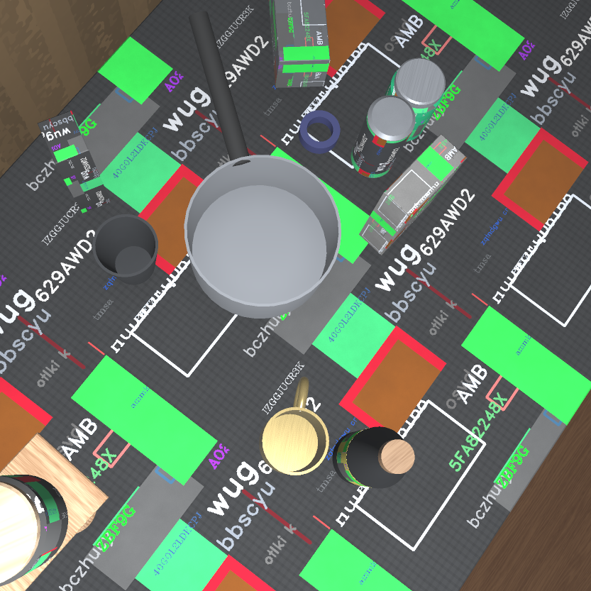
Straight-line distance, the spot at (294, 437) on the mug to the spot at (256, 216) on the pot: 263 millimetres.
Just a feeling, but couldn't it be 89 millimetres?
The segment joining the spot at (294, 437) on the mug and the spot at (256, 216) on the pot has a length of 263 millimetres.
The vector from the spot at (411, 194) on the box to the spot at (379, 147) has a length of 100 millimetres.
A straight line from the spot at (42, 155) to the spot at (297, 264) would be 328 millimetres long.
